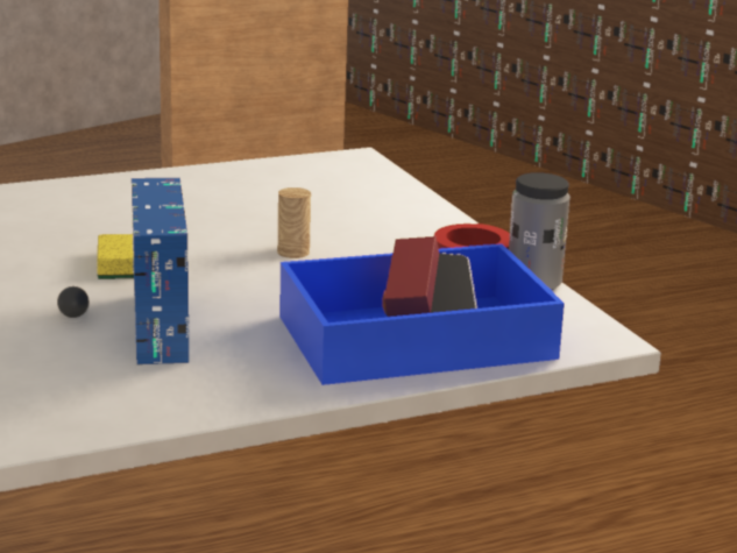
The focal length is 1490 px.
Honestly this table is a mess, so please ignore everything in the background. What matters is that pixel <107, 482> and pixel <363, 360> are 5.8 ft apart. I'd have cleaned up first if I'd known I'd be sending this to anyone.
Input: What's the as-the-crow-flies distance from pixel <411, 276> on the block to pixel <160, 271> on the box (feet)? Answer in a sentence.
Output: The vector from pixel <411, 276> on the block to pixel <160, 271> on the box has a length of 1 ft.
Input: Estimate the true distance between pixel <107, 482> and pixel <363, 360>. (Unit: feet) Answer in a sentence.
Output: The direct distance between pixel <107, 482> and pixel <363, 360> works out to 5.8 ft.
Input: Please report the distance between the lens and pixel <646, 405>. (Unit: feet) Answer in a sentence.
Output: The z-distance from the camera to pixel <646, 405> is 12.5 ft.
